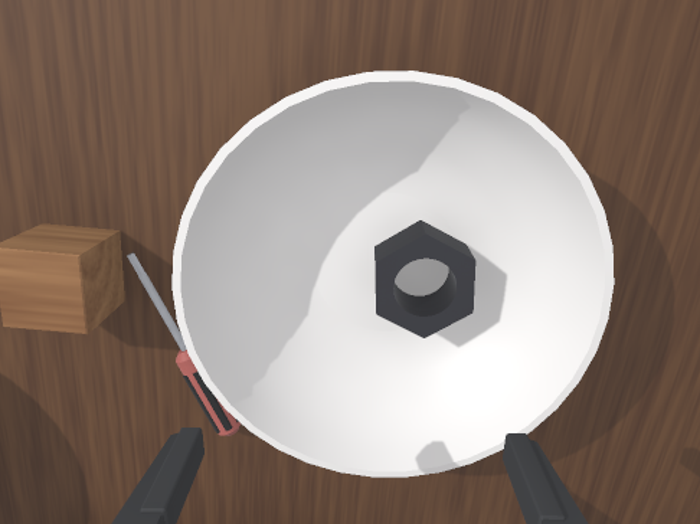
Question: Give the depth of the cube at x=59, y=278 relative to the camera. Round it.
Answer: 19cm, roughly.

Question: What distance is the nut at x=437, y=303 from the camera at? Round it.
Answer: The camera is 21cm from the nut at x=437, y=303.

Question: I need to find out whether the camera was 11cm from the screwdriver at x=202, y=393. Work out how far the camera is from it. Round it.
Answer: I'd say 23cm.

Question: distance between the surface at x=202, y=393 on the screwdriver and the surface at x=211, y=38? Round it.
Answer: Close to 15cm.

